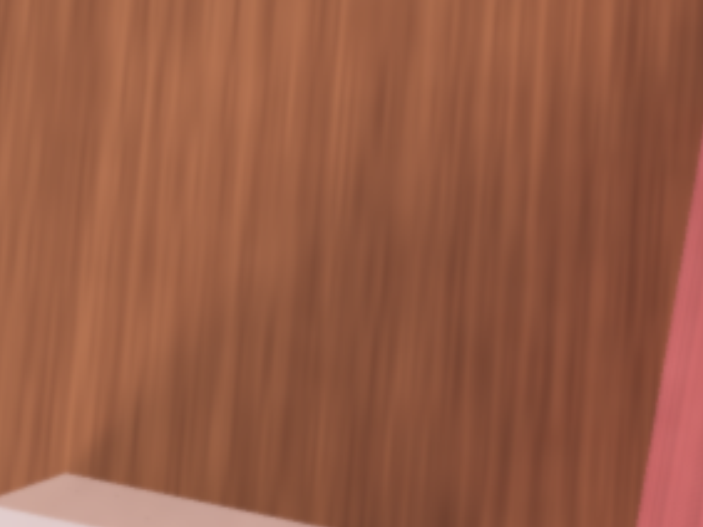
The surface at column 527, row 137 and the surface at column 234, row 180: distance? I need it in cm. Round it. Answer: roughly 4 centimetres
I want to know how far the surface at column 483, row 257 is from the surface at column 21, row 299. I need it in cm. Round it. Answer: Estimated: 6 centimetres.
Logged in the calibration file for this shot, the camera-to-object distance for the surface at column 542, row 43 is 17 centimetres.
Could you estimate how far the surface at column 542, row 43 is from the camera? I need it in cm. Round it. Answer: The depth is 17 centimetres.
